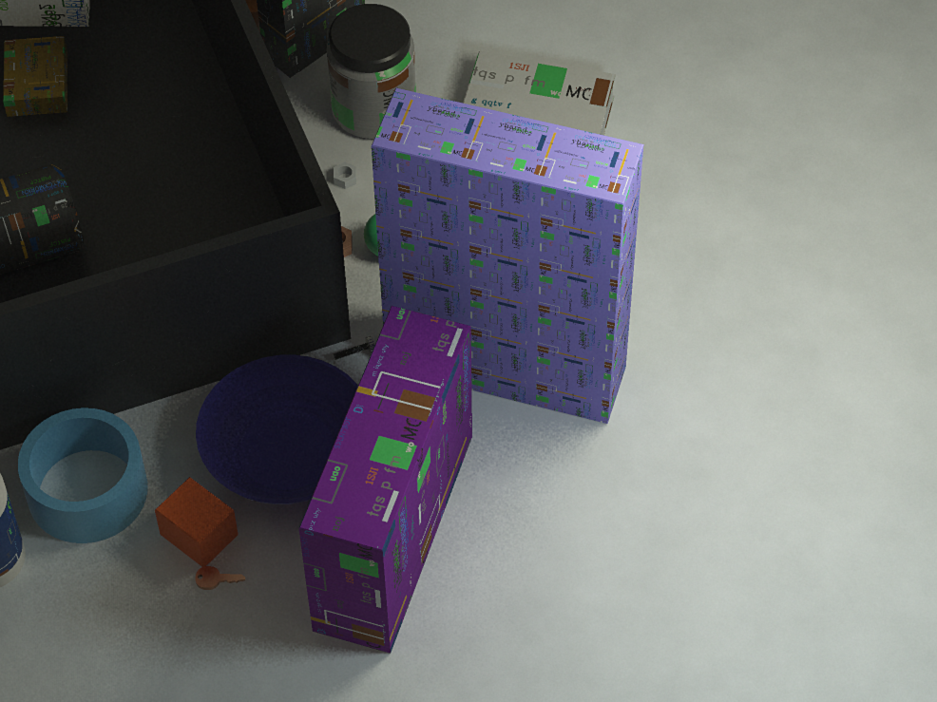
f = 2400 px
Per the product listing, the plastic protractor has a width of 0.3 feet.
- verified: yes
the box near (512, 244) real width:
0.6 feet
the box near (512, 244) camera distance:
5.8 feet
